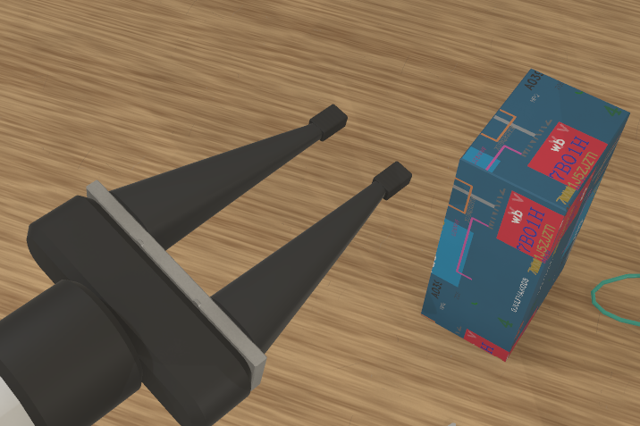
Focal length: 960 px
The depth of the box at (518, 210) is 525 mm.
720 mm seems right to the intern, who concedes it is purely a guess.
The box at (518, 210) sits 525 mm from the camera.
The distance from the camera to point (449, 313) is 624 mm.
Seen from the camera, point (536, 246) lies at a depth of 536 mm.
